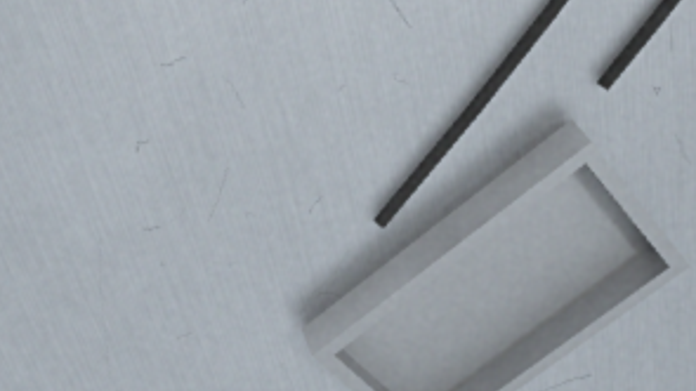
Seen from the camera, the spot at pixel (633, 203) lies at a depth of 0.469 m.
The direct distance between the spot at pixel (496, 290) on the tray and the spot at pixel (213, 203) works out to 0.123 m.
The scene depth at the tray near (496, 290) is 0.493 m.
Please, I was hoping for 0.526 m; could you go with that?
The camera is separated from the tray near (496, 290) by 0.493 m.
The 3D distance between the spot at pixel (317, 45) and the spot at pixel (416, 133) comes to 0.053 m.
